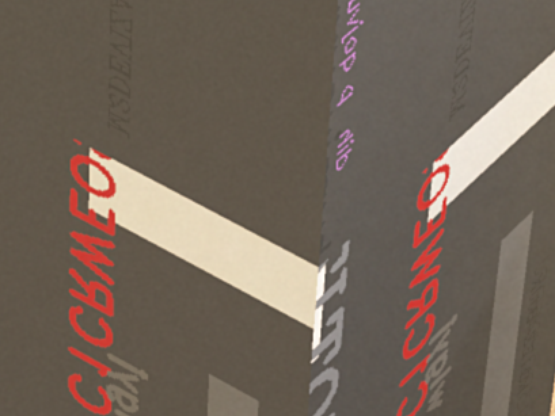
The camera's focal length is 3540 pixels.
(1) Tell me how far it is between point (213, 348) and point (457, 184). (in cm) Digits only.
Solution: 4.6
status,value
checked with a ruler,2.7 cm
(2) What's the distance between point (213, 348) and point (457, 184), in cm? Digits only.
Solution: 2.7
